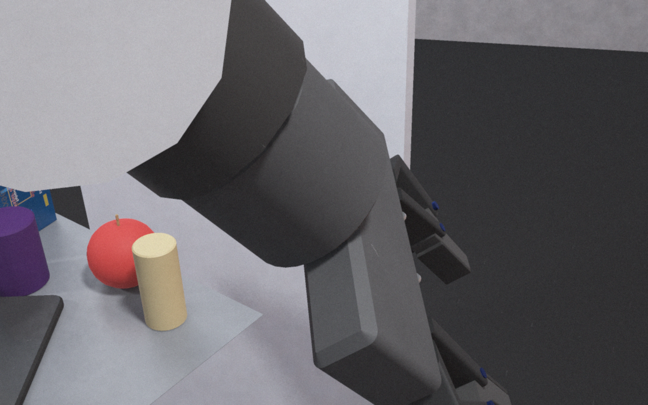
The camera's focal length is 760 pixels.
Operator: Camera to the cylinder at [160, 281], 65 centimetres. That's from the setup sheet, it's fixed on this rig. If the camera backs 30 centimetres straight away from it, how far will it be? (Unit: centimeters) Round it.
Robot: 95
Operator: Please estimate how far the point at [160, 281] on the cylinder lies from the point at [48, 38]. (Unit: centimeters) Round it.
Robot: 47
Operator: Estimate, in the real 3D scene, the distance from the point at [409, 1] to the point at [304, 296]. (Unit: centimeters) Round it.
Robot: 54
